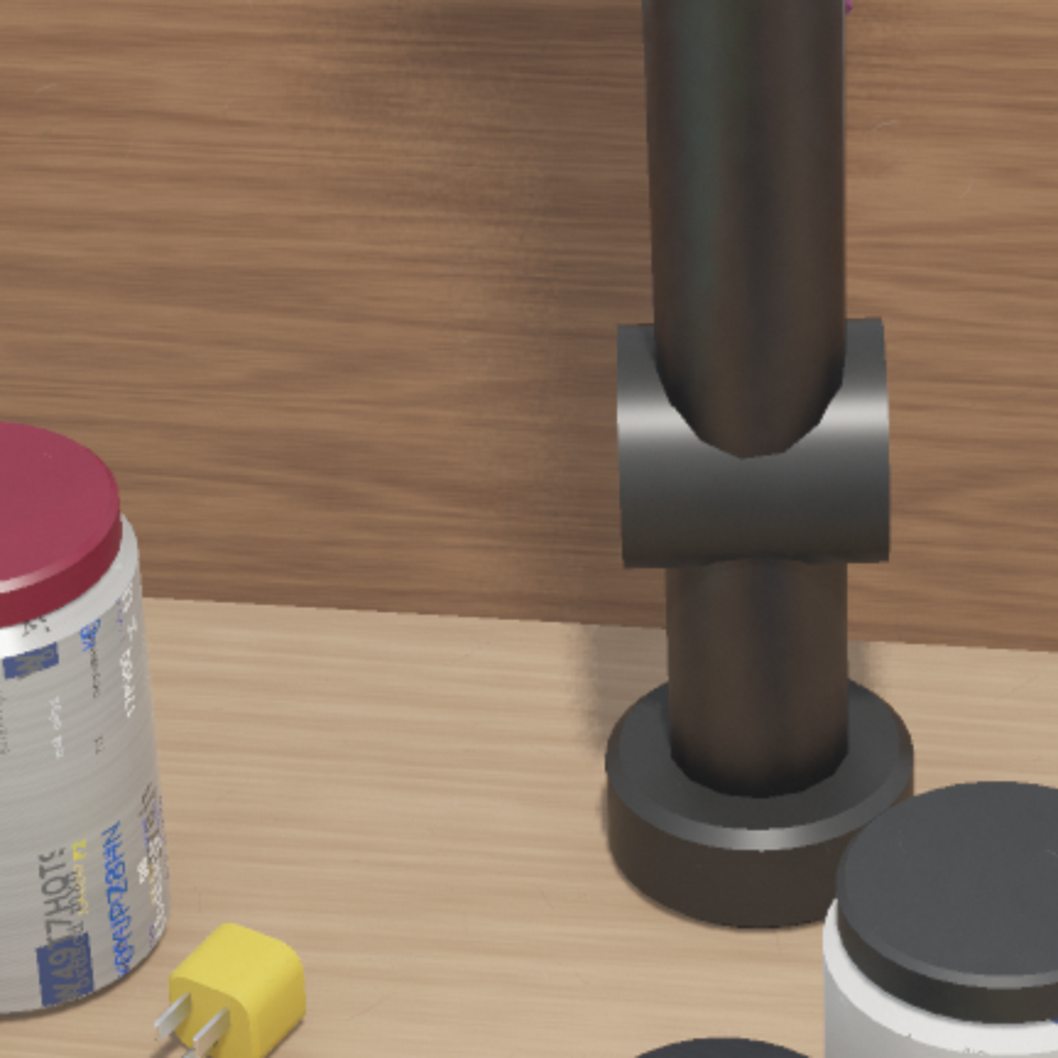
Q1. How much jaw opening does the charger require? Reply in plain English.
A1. Approximately 0.04 meters.

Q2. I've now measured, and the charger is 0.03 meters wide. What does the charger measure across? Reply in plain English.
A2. 0.03 meters

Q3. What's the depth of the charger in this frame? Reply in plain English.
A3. The camera is 1.12 meters from the charger.

